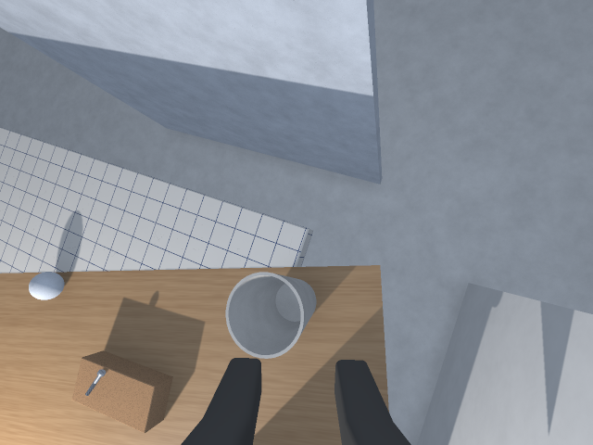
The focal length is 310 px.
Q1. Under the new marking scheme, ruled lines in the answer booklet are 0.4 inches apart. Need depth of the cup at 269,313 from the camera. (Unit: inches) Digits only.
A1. 14.3

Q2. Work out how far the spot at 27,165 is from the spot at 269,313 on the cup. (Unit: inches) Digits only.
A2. 20.9

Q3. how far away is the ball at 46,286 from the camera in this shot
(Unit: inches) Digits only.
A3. 18

